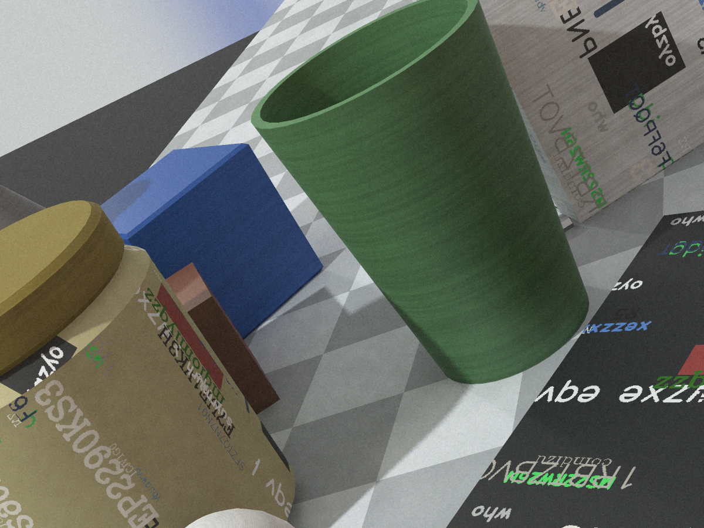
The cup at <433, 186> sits 32.2 centimeters from the camera.
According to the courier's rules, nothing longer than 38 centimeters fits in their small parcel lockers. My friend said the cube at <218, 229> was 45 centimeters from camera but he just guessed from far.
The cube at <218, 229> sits 46.9 centimeters from the camera.
